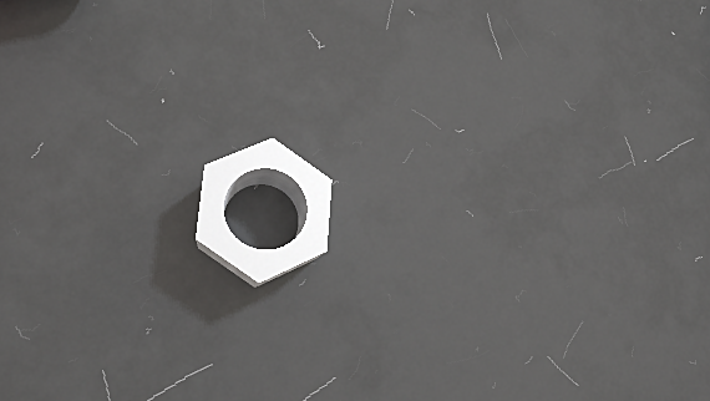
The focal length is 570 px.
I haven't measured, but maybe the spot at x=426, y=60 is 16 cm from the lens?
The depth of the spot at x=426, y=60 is 18.1 cm.
